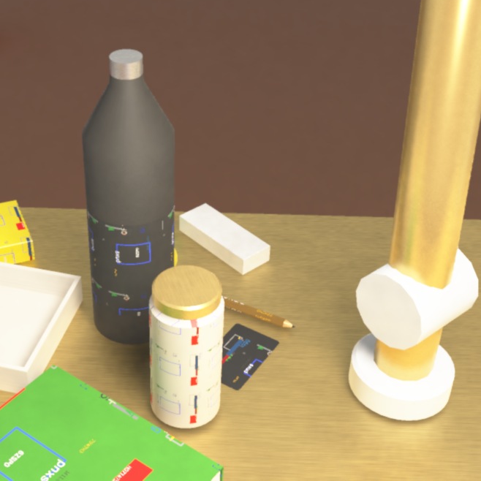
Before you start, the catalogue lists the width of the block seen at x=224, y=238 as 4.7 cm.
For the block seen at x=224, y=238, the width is 4.7 cm.
